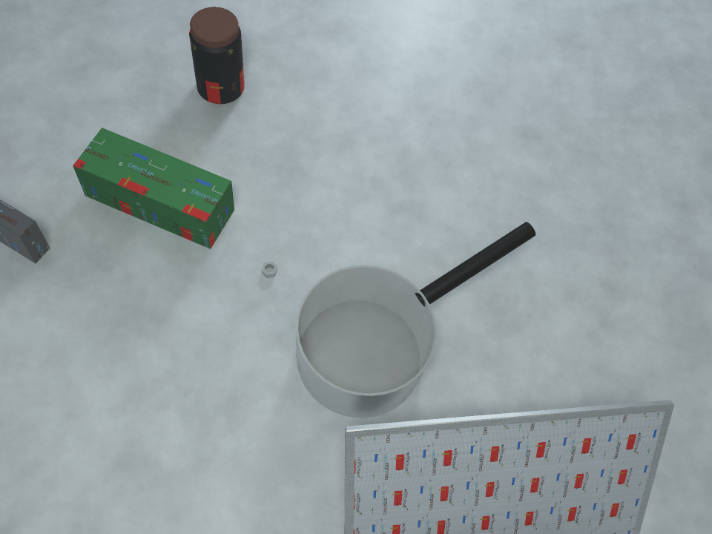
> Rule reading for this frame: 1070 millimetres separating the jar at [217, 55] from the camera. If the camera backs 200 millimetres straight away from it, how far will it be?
1270 millimetres
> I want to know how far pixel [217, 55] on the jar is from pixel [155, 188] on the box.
217 millimetres
